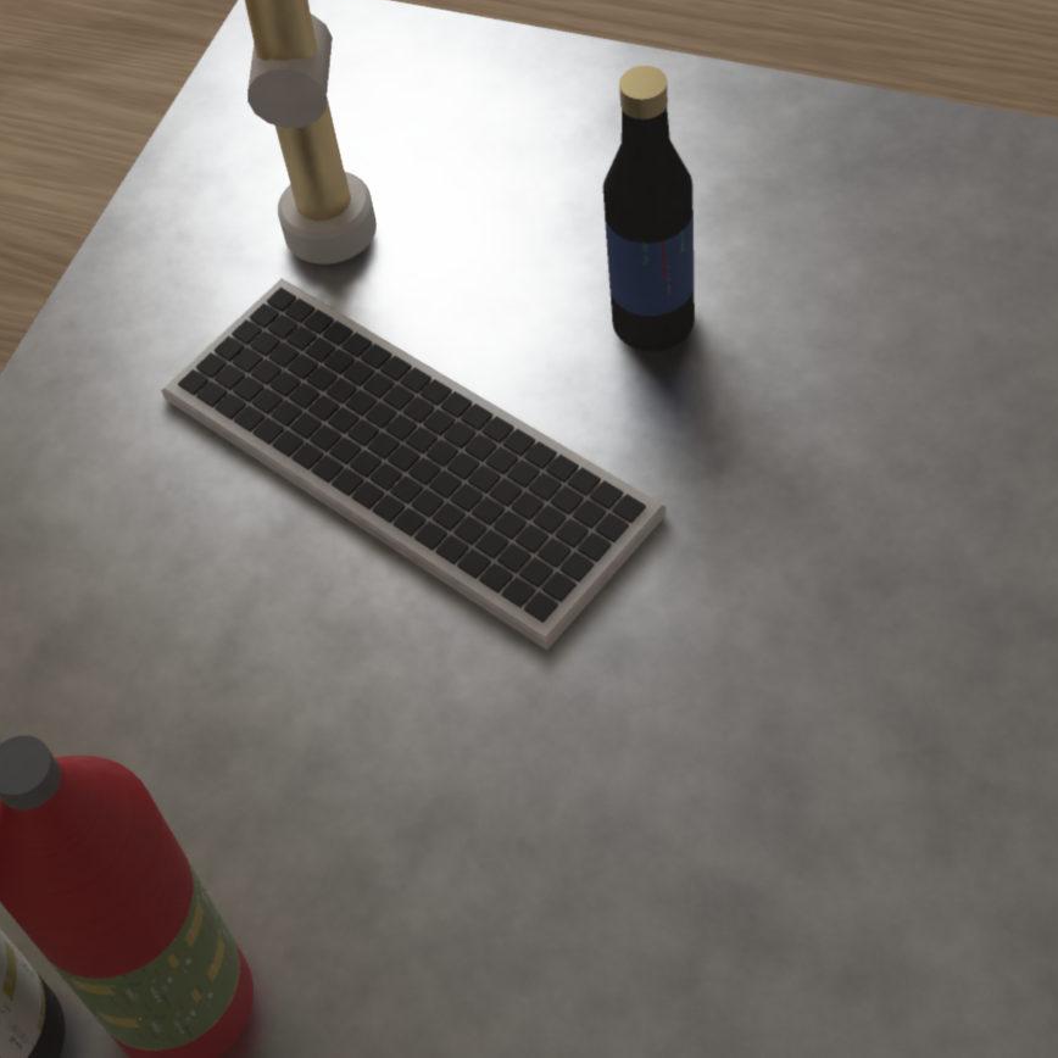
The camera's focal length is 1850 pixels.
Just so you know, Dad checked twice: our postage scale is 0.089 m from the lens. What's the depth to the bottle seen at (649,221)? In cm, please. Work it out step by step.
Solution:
True span ~ 5.8 cm
Edges: (605, 209), (692, 207)
Span in the image = sqrt((692 - 605)**2 + (209 - 207)**2) = 87 px
Distance = focal length * true span / span in the image = 1850 * 5.8 / 87 = 123.3 cm
